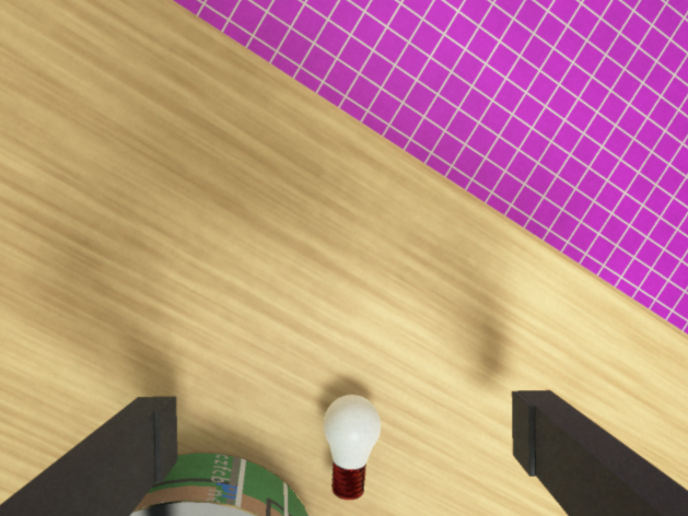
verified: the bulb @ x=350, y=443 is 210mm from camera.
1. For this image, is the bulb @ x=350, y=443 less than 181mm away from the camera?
no
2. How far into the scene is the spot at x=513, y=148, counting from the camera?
approximately 1113mm
